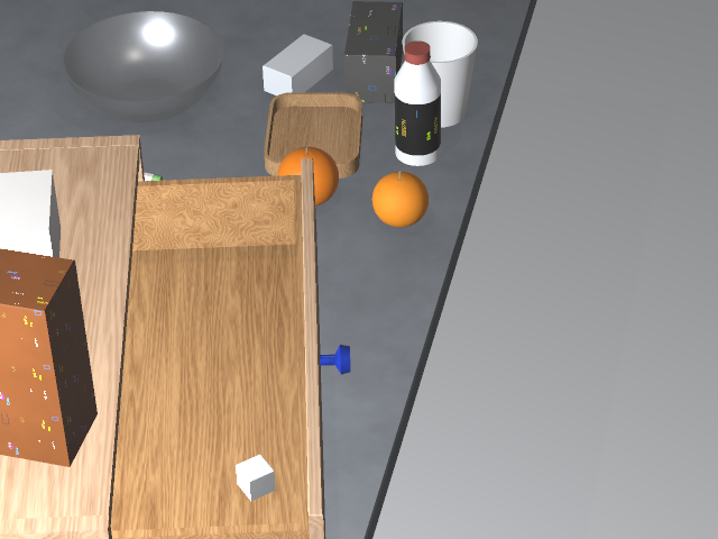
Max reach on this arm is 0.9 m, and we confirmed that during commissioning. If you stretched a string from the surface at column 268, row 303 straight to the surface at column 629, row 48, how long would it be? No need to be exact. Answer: 1.9 m
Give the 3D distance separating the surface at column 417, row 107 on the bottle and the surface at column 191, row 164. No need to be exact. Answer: 0.3 m
